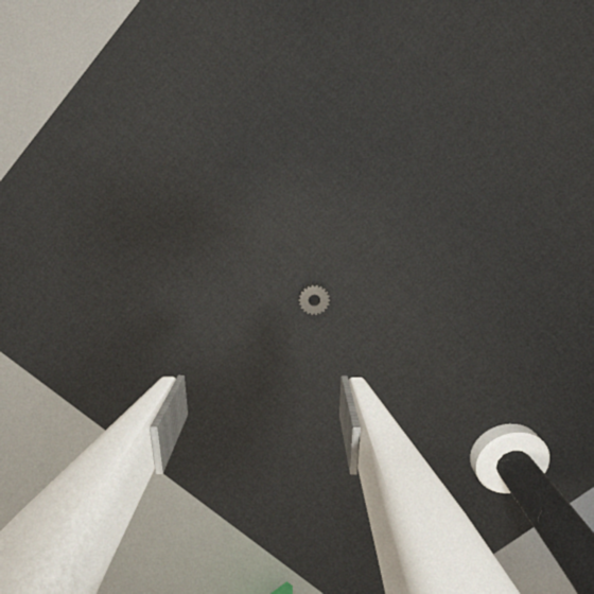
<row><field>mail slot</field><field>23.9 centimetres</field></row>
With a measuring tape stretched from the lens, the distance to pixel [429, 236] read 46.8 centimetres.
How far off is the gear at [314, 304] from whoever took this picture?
roughly 47.7 centimetres
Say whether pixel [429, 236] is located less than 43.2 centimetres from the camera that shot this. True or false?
false
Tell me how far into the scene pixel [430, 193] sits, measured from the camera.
roughly 45.4 centimetres
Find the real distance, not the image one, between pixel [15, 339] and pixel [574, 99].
roughly 71.3 centimetres
